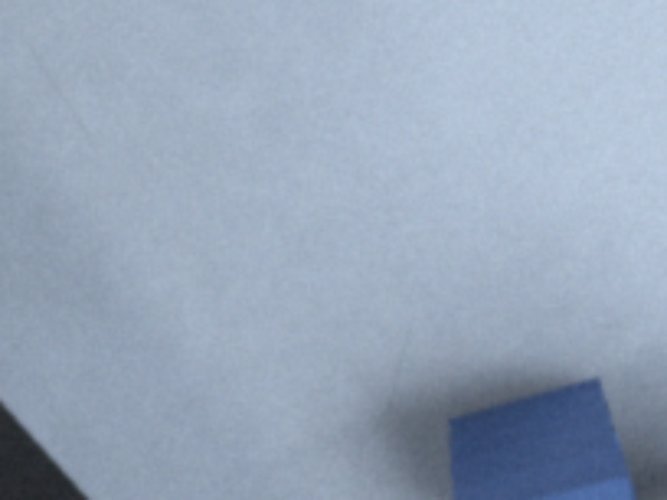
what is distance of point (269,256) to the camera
about 0.195 m
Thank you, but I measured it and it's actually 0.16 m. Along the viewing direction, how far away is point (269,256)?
0.16 m
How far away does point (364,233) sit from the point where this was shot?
about 0.158 m
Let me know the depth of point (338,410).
about 0.171 m
